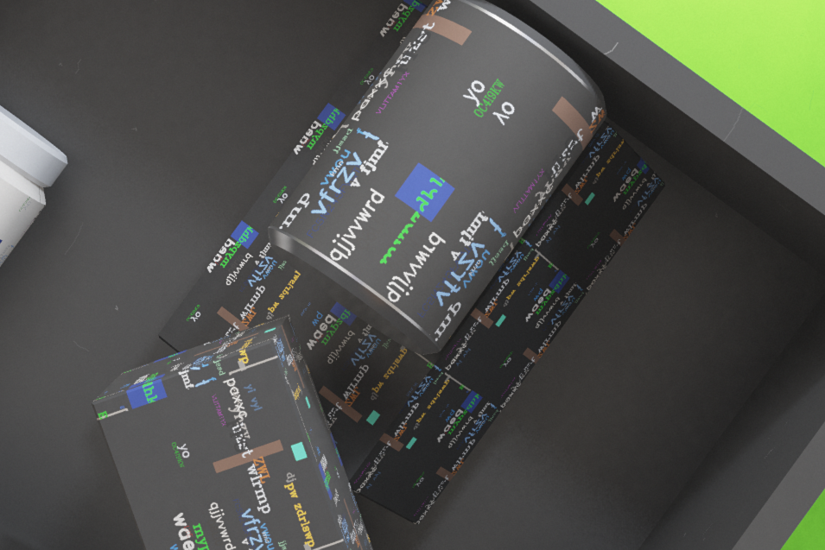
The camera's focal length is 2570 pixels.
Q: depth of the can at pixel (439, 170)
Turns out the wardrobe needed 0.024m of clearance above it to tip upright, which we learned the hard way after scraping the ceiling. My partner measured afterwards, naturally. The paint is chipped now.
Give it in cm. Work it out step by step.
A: Real size ≈ 7.3 cm
Endpoints: (354, 107), (526, 230)
Apparent size = √((526 − 354)² + (230 − 107)²) = 211 px
Distance = focal length × real size / apparent size = 2570 × 7.3 / 211 = 88.9 cm
